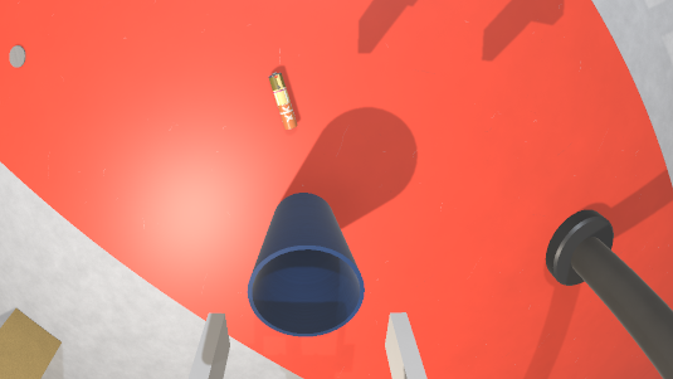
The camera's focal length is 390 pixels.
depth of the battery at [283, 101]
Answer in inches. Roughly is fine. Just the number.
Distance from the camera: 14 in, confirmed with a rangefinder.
14
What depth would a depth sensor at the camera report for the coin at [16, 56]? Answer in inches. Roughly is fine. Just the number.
12
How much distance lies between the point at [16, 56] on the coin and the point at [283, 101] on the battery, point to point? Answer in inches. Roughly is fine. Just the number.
12
